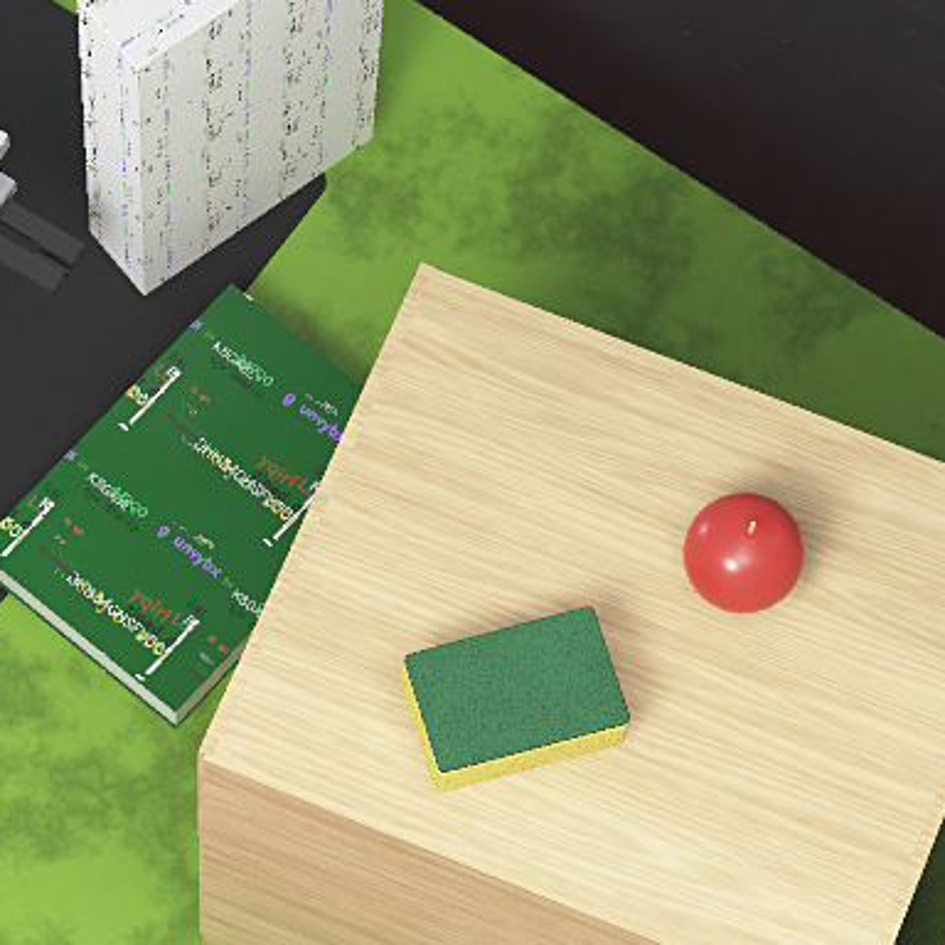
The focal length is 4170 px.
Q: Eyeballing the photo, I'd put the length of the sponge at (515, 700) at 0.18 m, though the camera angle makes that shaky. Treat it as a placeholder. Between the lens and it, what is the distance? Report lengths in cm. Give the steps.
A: Actual size ≈ 10.8 cm
Endpoints: (415, 725), (613, 673)
Apparent size = √((613 - 415)² + (725 - 673)²) = 205 px
Distance = focal length · actual size / apparent size = 4170 · 10.8 / 205 = 219.7 cm
